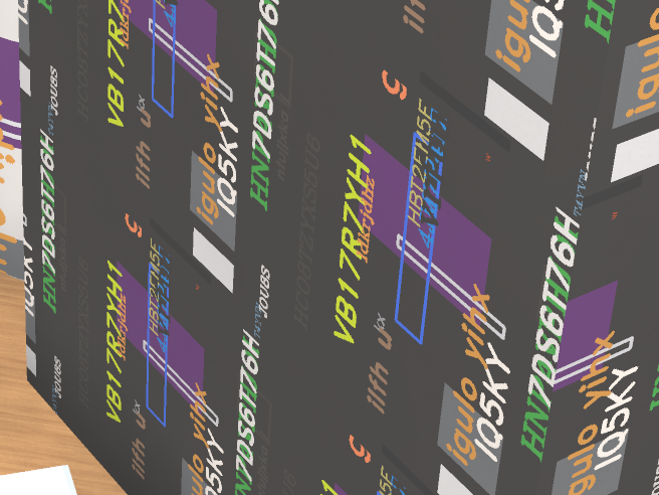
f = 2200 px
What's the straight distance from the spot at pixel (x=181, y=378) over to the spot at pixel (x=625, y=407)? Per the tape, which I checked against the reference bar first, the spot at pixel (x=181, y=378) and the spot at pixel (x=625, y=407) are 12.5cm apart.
The 3D distance between the spot at pixel (x=181, y=378) and the spot at pixel (x=625, y=407) comes to 12.5cm.
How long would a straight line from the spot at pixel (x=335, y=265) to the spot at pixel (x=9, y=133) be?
Taking depth into account, the spot at pixel (x=335, y=265) and the spot at pixel (x=9, y=133) are 16.2cm apart.
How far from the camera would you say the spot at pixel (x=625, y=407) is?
The distance from the camera to the spot at pixel (x=625, y=407) is 36.2cm.
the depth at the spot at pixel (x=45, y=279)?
The spot at pixel (x=45, y=279) is at a depth of 50.2cm.
